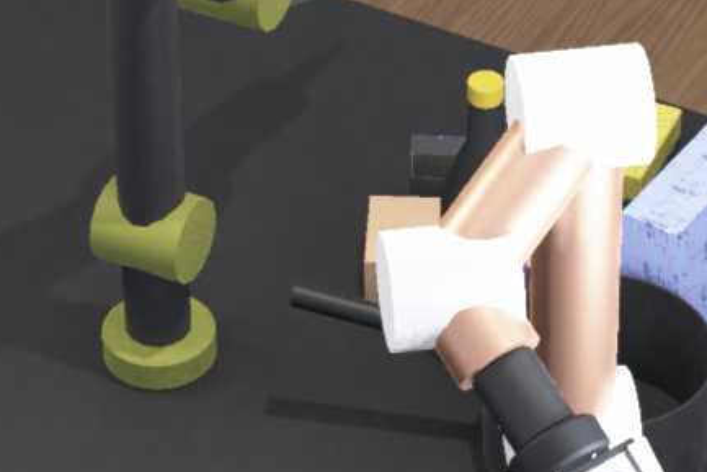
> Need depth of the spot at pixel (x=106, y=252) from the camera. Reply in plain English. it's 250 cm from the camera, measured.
That's 250 cm.
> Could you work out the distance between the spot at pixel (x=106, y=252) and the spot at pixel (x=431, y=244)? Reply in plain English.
It comes to 44 cm.
